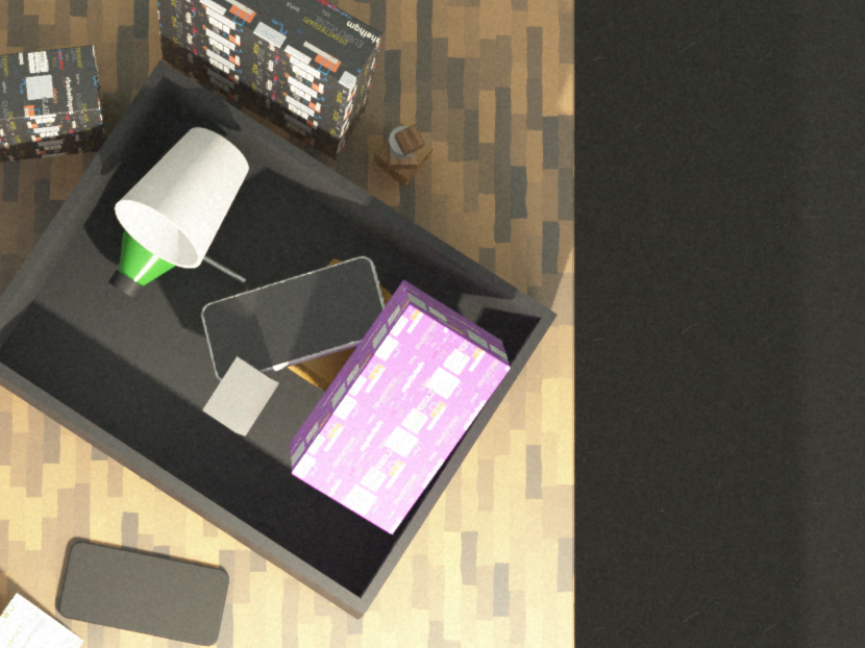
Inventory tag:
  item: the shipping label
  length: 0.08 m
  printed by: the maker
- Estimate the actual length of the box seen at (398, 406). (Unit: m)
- 0.18 m
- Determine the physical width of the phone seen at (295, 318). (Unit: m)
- 0.07 m
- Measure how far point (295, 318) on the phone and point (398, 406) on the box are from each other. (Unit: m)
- 0.15 m
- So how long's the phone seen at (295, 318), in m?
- 0.15 m
